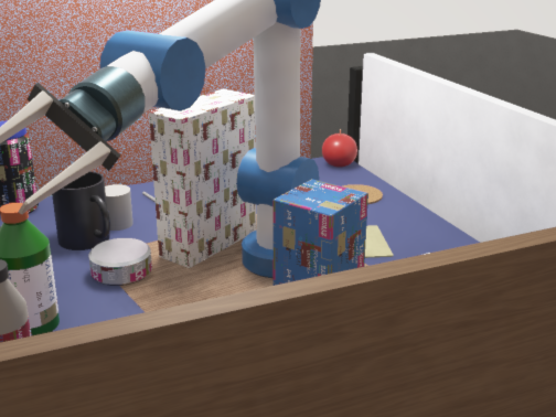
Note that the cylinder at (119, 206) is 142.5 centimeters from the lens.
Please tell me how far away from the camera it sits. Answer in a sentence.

The camera sees the cylinder at (119, 206) at a depth of 142.5 centimeters.

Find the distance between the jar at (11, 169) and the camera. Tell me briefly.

The depth at the jar at (11, 169) is 145.6 centimeters.

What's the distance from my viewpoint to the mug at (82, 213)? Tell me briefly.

The mug at (82, 213) sits 133.5 centimeters from the camera.

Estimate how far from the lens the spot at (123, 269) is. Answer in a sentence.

The spot at (123, 269) has a depth from the camera of 122.4 centimeters.

